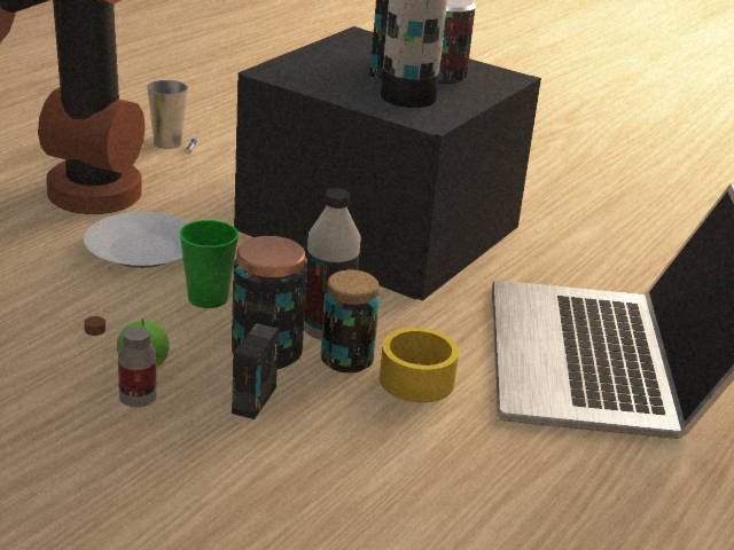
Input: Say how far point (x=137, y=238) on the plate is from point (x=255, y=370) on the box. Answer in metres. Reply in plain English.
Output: I get 0.46 meters.
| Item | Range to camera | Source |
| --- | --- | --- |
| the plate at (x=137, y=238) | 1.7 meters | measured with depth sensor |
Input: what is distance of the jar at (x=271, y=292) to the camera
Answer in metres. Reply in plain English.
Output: Depth: 1.38 meters.
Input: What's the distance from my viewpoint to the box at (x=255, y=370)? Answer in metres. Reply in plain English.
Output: The depth is 1.32 meters.
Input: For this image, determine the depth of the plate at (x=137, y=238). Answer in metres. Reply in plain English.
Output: The depth is 1.7 meters.
